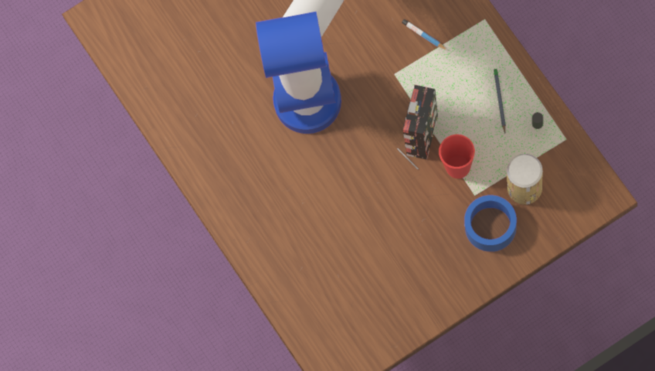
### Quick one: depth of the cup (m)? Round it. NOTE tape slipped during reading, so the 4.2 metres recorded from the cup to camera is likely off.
5.3 metres

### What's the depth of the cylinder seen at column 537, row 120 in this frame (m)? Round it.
5.3 metres

